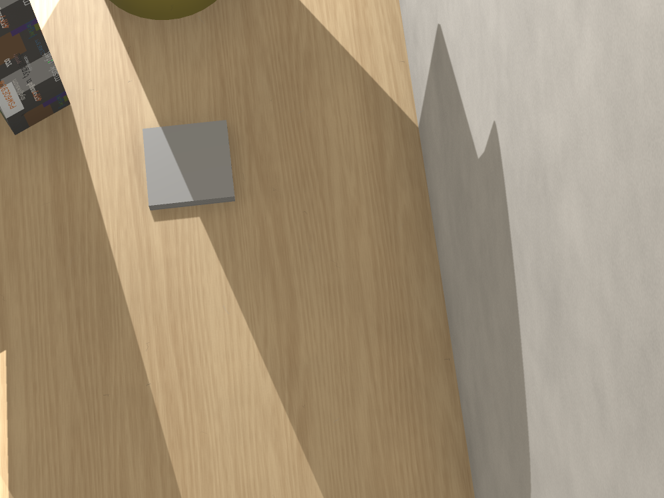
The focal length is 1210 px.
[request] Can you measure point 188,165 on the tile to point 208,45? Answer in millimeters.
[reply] 81 millimeters
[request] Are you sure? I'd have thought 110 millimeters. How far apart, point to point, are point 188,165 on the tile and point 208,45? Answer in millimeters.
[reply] 81 millimeters
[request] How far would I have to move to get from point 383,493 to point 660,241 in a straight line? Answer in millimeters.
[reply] 357 millimeters
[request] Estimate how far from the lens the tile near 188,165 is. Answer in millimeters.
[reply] 674 millimeters
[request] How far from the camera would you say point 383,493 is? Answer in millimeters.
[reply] 619 millimeters
